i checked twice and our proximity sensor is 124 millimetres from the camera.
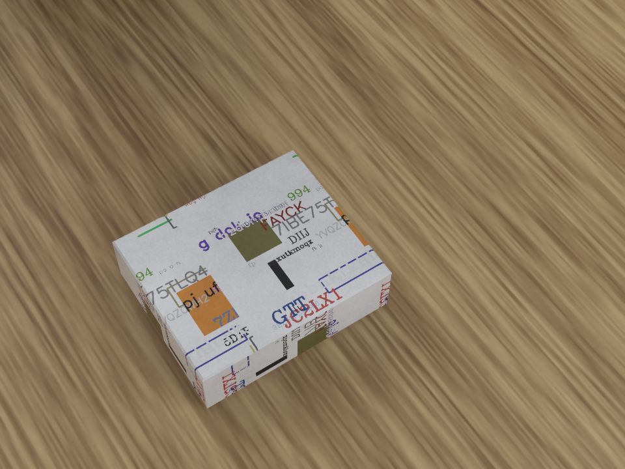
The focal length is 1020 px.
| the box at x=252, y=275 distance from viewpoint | 399 millimetres. |
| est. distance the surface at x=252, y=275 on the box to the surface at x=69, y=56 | 168 millimetres. |
